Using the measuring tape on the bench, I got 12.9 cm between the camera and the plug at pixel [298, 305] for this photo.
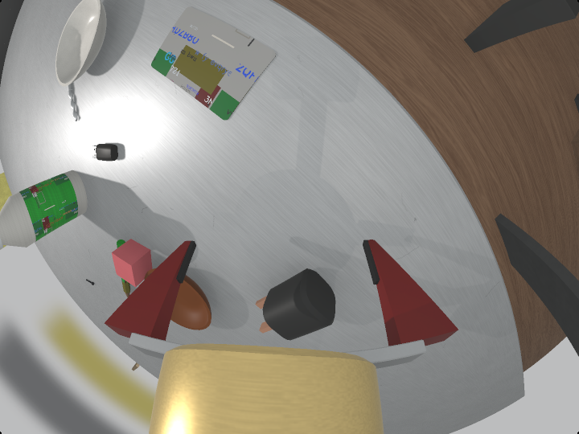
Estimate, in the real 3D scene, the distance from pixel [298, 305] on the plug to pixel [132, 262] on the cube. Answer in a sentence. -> I get 15.5 cm.
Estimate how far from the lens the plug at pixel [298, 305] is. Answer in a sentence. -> The depth is 12.9 cm.
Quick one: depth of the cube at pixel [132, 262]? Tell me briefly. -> 16.8 cm from the camera.
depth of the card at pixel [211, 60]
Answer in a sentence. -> The depth is 11.4 cm.
